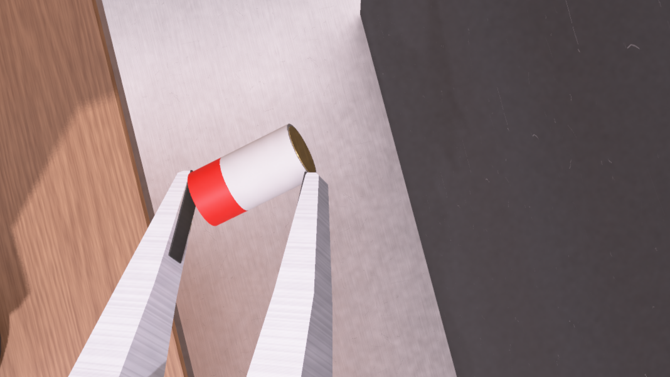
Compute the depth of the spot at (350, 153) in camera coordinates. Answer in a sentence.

Measured from the camera, the spot at (350, 153) is 64.7 inches away.

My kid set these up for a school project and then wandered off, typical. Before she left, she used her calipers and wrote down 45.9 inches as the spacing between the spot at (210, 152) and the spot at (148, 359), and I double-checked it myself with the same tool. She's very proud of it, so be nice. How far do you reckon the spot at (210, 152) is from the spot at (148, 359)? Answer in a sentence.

From the spot at (210, 152) to the spot at (148, 359) it is 45.9 inches.

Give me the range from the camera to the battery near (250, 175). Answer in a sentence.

The scene depth at the battery near (250, 175) is 19.5 inches.

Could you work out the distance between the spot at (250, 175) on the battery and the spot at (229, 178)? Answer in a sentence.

From the spot at (250, 175) on the battery to the spot at (229, 178) it is 0.4 inches.

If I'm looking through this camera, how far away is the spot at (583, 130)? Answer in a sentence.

The spot at (583, 130) has a depth from the camera of 20.7 inches.

